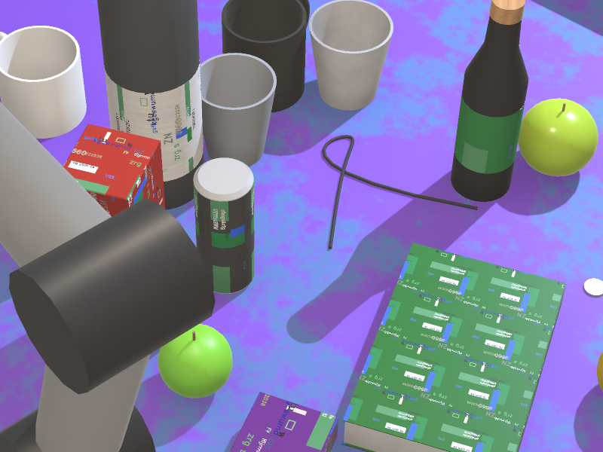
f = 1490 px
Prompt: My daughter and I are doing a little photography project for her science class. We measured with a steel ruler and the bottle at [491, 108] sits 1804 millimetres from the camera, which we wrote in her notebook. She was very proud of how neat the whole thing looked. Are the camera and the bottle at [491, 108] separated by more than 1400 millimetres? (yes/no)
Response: yes

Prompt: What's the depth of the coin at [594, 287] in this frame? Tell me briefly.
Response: 1827 millimetres from the camera.

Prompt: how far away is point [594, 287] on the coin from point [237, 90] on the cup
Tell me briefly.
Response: It comes to 528 millimetres.

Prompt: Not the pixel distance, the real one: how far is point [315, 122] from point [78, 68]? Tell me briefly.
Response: Straight line: 325 millimetres.

